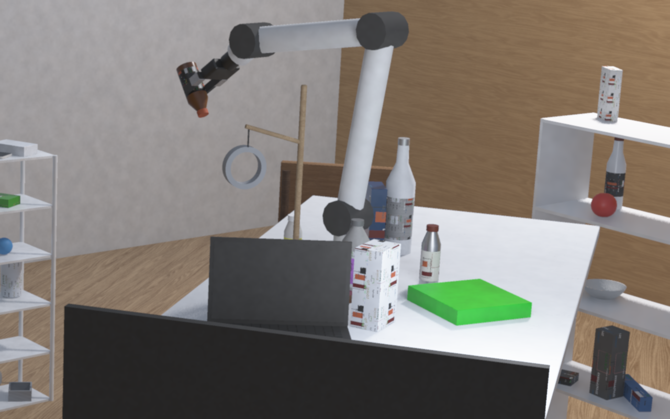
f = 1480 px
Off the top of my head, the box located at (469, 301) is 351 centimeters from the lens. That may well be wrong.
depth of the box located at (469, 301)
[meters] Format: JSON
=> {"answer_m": 3.33}
